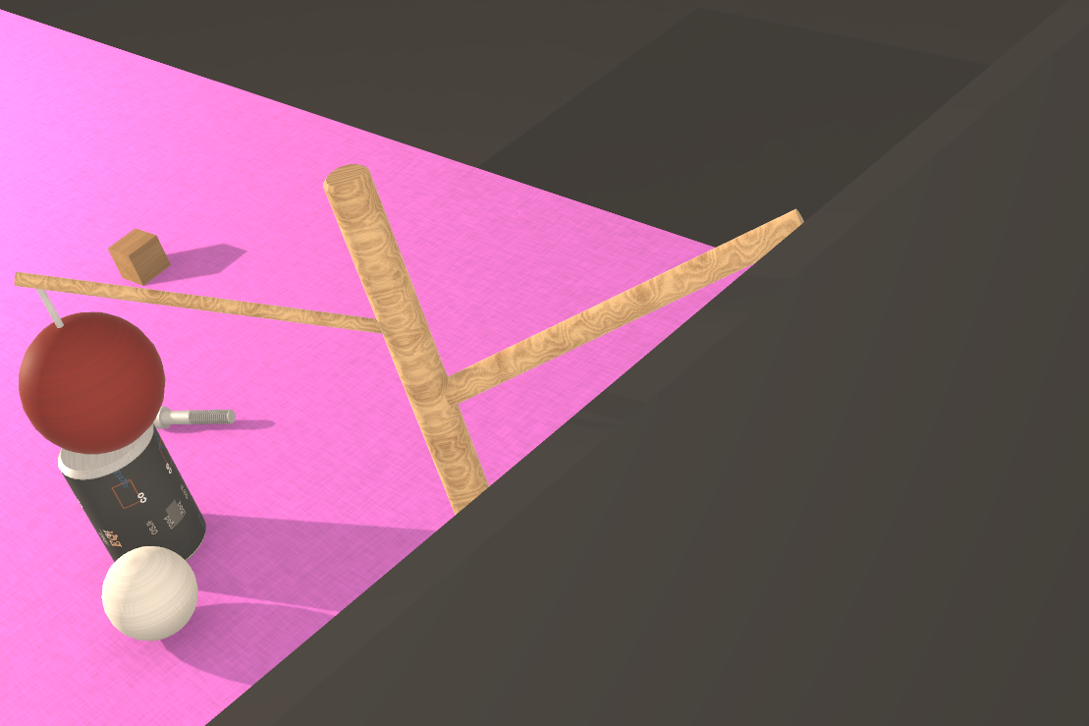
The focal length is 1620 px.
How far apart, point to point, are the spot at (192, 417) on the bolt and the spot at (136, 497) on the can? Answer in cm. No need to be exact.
18 cm

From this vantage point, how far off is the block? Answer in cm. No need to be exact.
Somewhere near 156 cm.

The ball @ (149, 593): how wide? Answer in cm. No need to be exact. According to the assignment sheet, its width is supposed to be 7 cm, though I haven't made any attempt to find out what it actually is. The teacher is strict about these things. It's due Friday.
About 6 cm.

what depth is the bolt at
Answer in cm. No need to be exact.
That's 135 cm.

